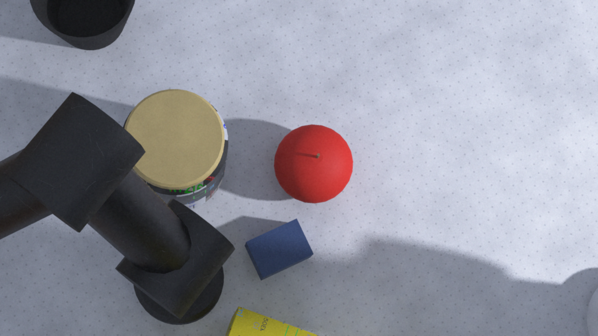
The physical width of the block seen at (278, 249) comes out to 3.5 cm.
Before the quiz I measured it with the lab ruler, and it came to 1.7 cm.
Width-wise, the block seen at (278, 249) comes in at 1.7 cm.
